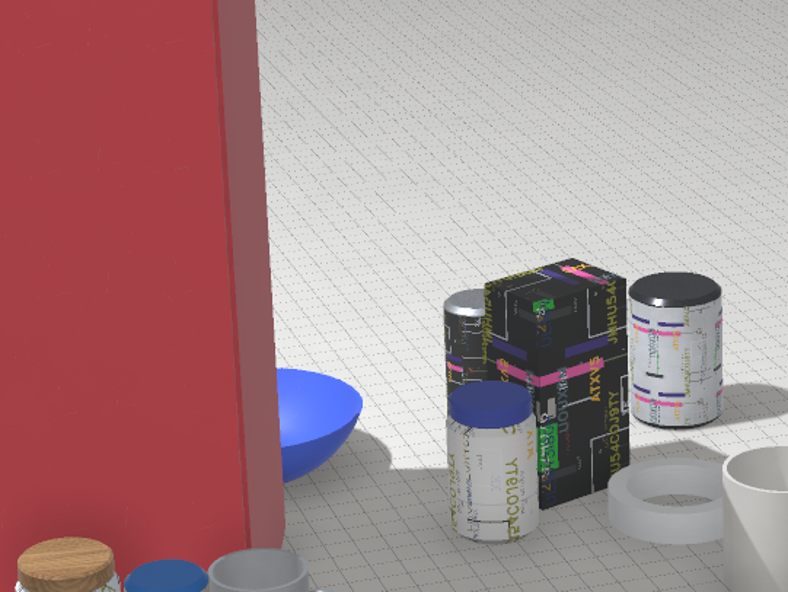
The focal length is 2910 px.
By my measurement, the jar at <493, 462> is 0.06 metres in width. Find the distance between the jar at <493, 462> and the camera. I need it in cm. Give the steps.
Actual size ≈ 6.0 cm, as given
Endpoints: (447, 463), (536, 460)
Size in the image = √((536 - 447)² + (463 - 460)²) = 89 px
Distance from the camera = focal length × actual size / size in the image = 2910 × 6.0 / 89 = 196.2 cm
